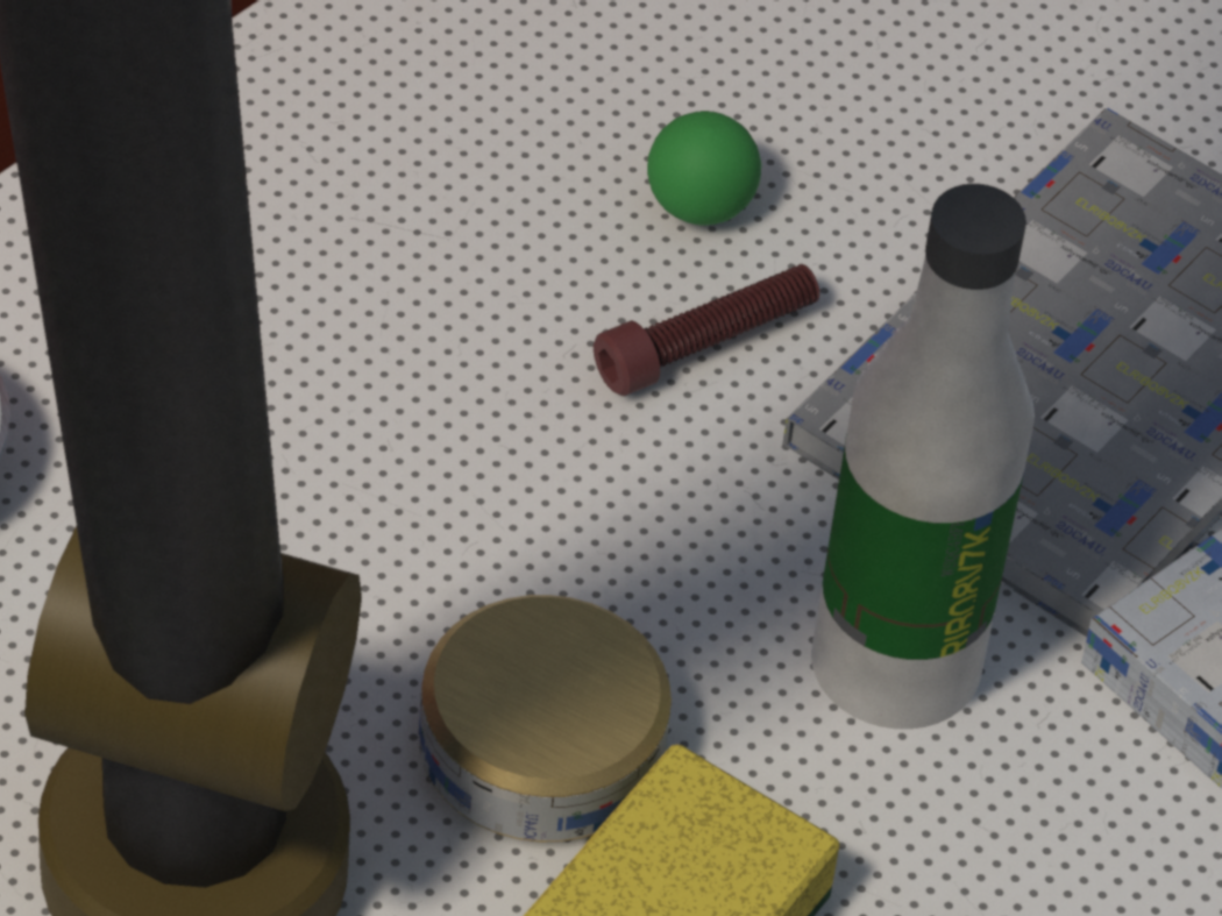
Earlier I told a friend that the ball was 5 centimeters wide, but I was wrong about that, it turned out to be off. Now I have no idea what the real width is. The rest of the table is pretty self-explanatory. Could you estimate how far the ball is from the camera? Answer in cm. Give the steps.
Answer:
Real span ≈ 4.2 cm
Edges: (647, 168), (760, 168)
Apparent span = 760 - 647 = 113 px
Focal length ≈ 4950 px
Distance from the camera = focal length × real span / apparent span = 4950 × 4.2 / 113 = 184.0 cm
